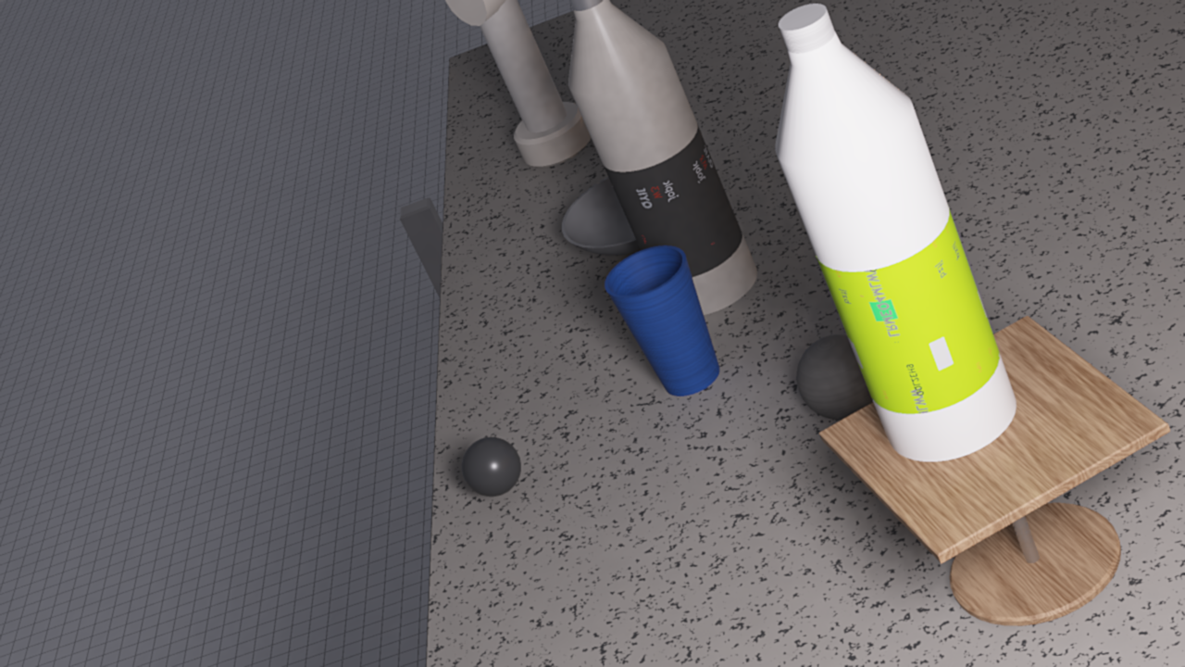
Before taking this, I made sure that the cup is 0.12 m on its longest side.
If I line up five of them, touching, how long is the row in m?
0.6 m
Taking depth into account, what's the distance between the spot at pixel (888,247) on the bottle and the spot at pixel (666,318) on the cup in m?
About 0.44 m
